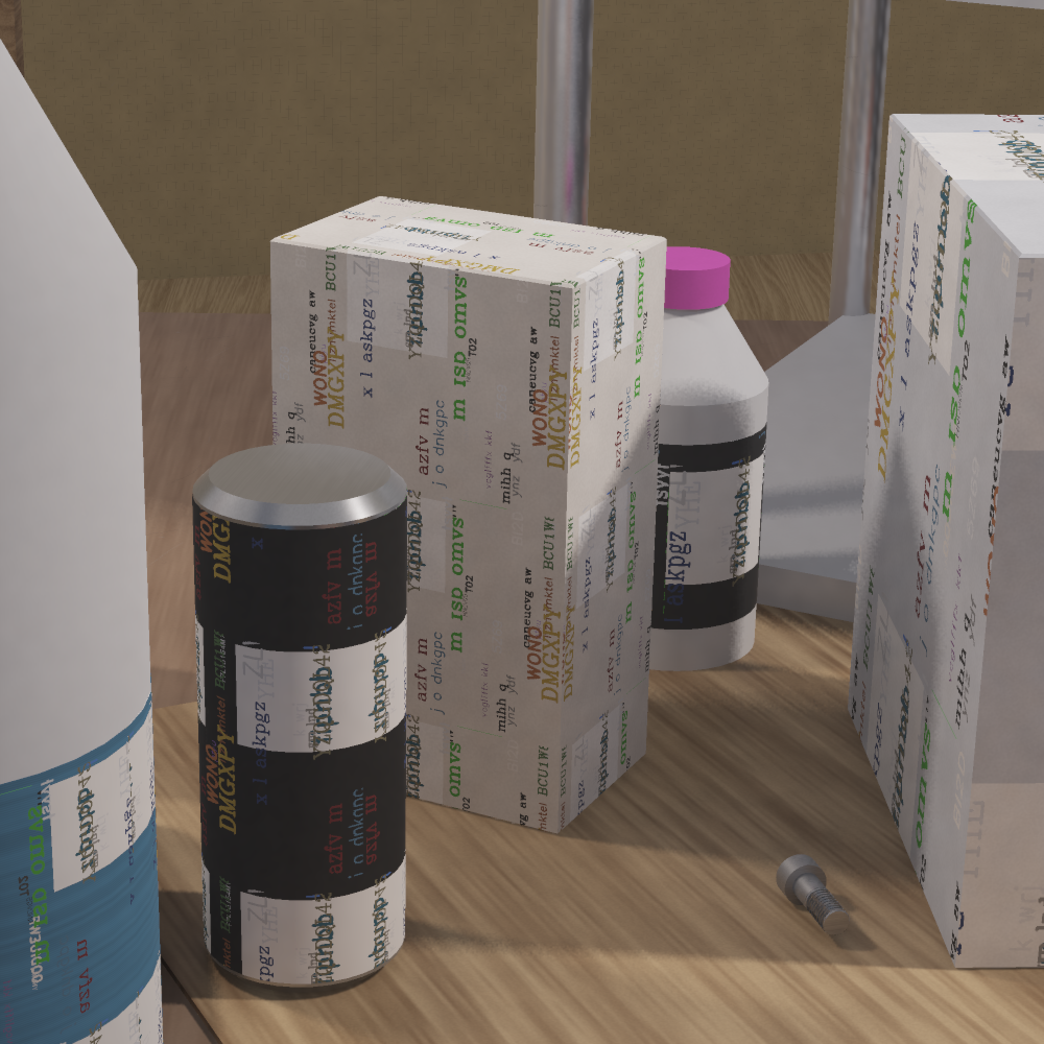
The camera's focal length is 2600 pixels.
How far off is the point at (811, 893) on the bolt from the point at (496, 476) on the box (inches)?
About 5.6 in

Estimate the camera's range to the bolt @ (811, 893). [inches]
About 27.7 in

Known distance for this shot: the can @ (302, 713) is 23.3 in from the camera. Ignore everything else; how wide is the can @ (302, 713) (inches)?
About 1.9 in

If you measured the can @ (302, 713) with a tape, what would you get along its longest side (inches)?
About 5.1 in

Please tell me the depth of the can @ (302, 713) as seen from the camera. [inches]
23.3 in

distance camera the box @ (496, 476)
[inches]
About 26.5 in

